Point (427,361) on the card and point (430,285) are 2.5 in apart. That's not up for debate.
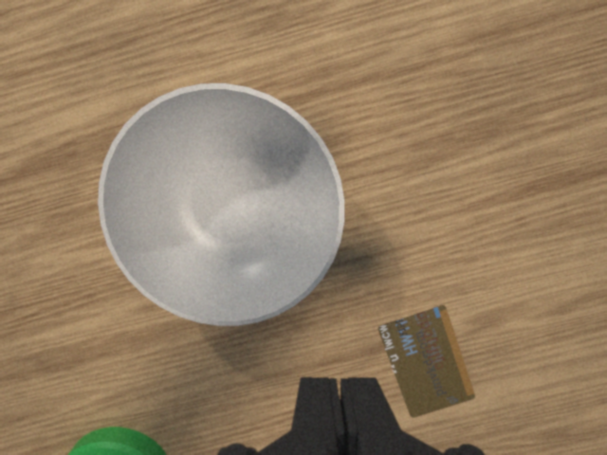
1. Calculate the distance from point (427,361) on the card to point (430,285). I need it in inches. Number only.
2.5
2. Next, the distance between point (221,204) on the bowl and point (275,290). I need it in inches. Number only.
2.9
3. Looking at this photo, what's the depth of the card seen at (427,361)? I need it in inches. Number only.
12.9
